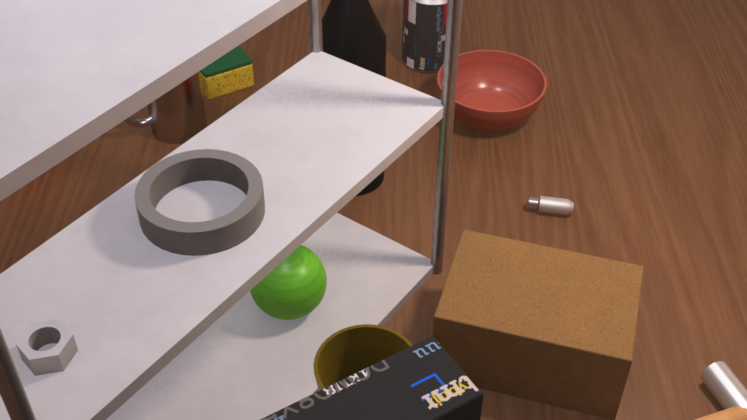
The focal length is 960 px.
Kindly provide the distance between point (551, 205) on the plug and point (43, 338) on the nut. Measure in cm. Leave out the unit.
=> 59.7
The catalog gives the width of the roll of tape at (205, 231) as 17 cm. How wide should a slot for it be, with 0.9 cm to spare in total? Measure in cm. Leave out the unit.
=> 17.9
